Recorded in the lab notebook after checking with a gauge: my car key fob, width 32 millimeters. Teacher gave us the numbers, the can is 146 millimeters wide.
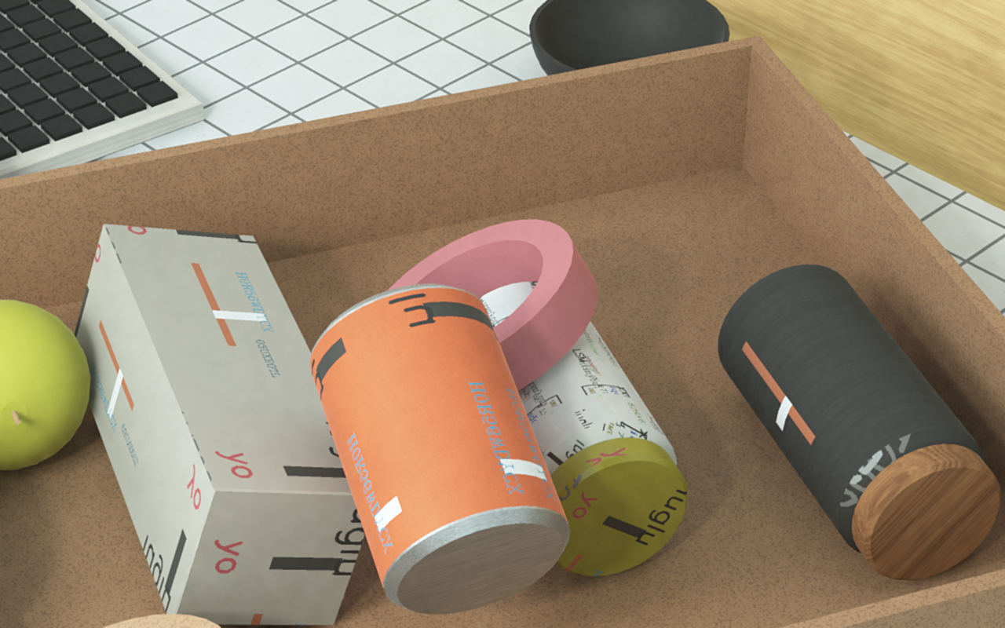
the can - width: 146 millimeters
